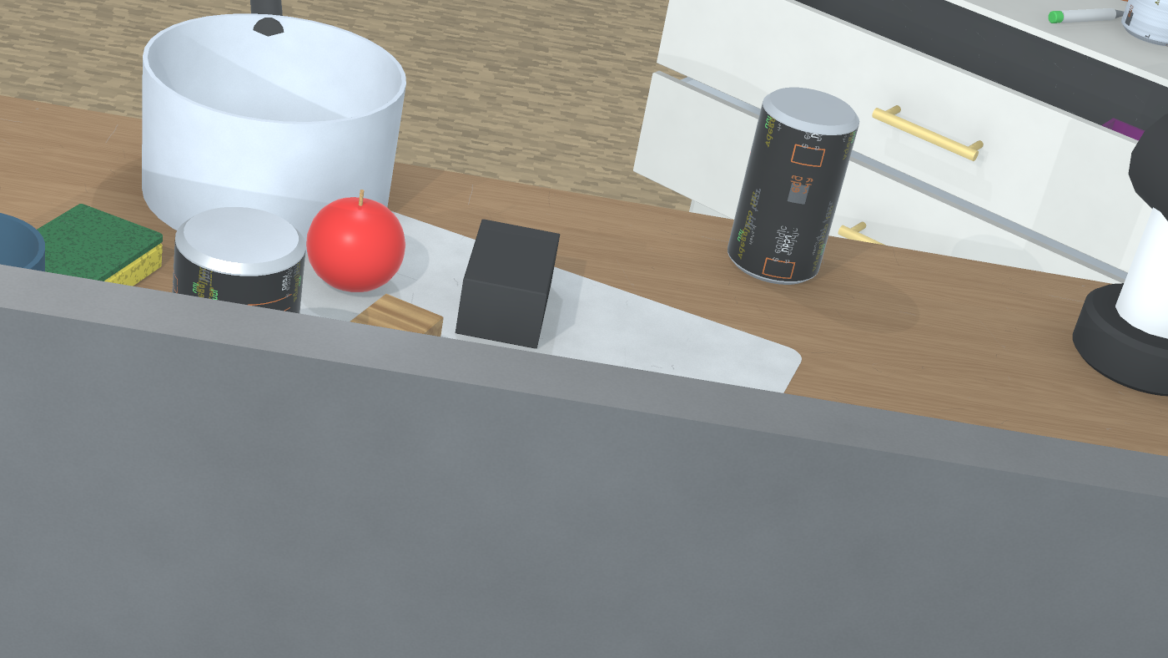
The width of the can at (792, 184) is 0.07 meters.
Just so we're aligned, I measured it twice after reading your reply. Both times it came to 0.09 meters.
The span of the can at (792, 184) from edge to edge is 0.09 meters.
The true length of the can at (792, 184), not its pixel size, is 0.19 meters.
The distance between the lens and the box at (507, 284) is 1.45 meters.
